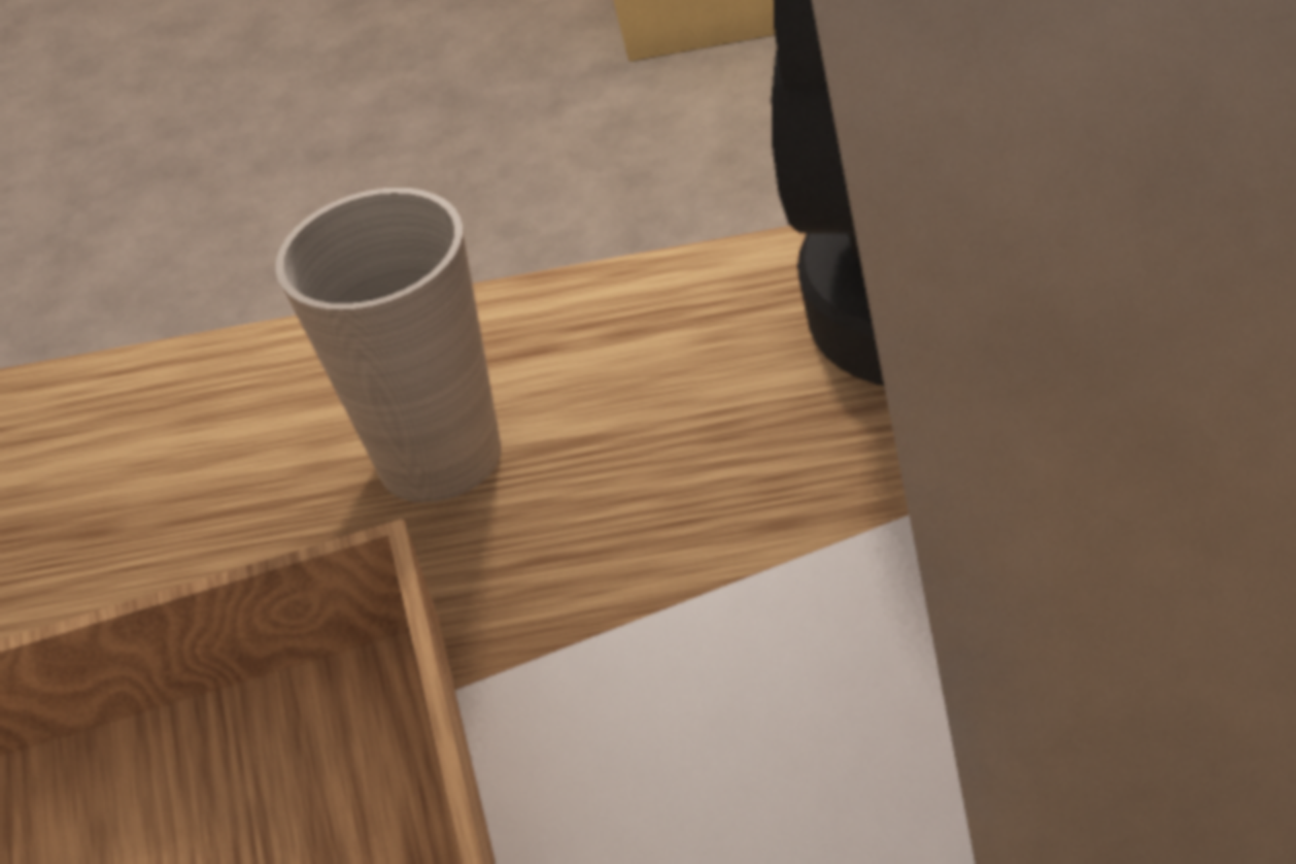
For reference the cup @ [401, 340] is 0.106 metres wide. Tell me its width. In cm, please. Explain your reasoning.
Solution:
True size ~ 10.6 cm, as given
There's nothing to calculate: the width is 10.6 cm.
